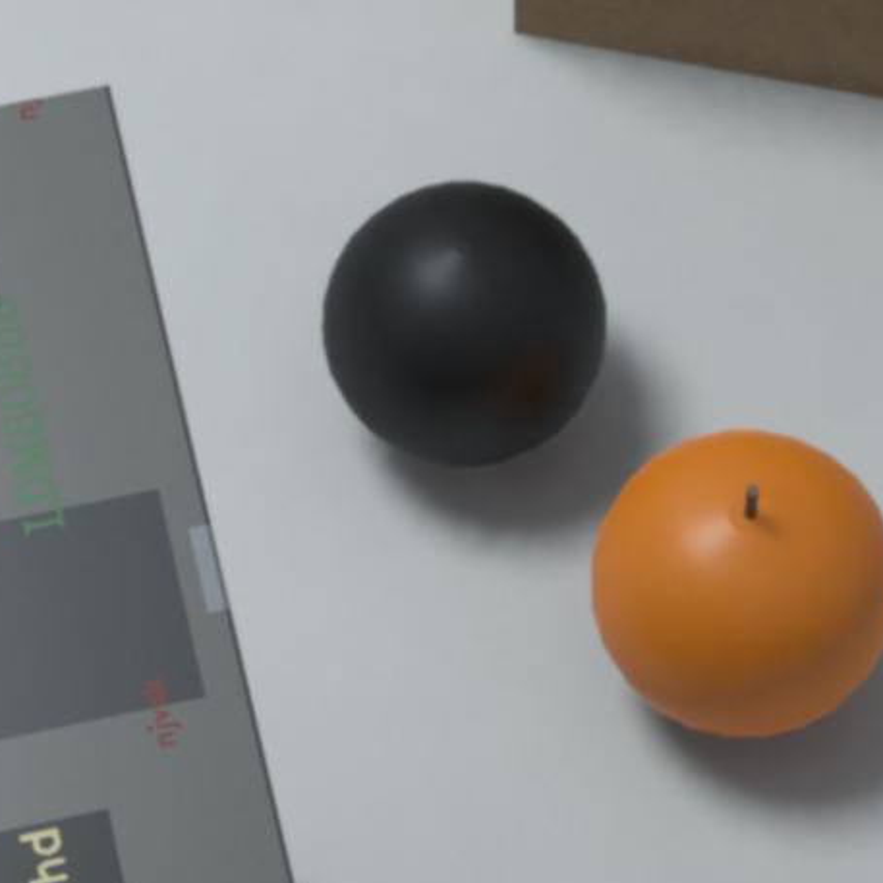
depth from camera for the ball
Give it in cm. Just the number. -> 97.7
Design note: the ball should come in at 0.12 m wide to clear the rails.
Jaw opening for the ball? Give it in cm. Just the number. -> 5.8
